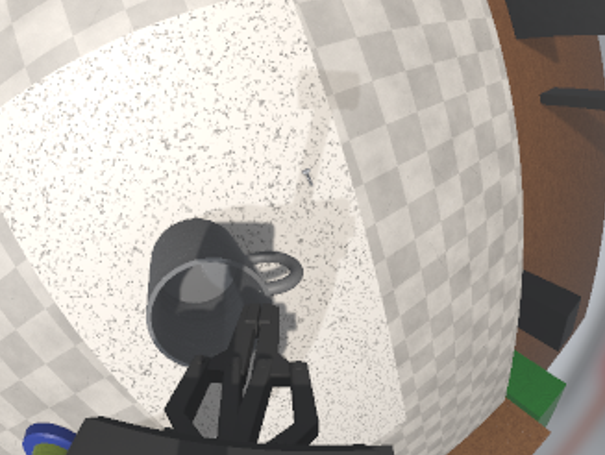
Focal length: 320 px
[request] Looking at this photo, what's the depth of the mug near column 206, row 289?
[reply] ~10.8 inches
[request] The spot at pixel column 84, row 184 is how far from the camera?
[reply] ~8.4 inches
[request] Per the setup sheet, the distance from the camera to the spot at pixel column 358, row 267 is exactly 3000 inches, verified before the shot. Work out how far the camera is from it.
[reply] 3000 inches can't be right. It looks like about 13.5 inches.
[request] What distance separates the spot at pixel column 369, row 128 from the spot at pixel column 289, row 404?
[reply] ~13.2 inches
